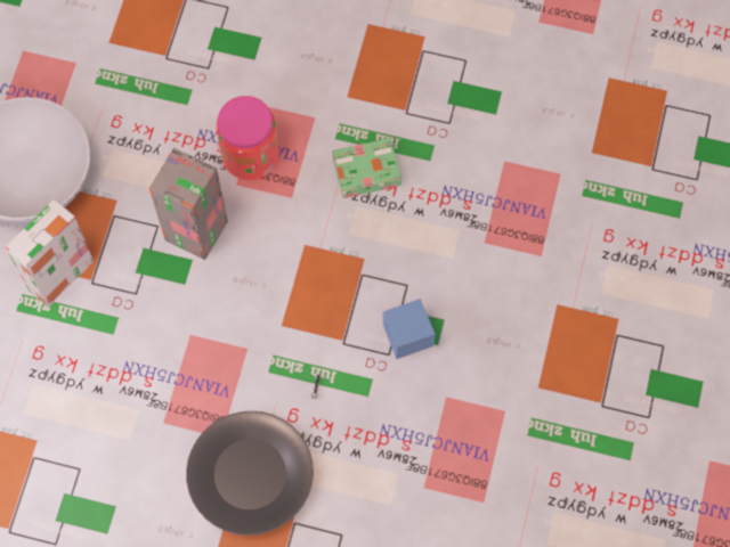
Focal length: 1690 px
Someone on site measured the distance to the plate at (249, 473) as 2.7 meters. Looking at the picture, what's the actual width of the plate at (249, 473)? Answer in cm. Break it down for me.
Distance from the camera = 270.0 cm (from the question)
Endpoints: (186, 472), (313, 472)
Apparent span = 313 - 186 = 127 px
True span = distance from the camera · apparent span / focal length = 270.0 · 127 / 1690 = 20.3 cm
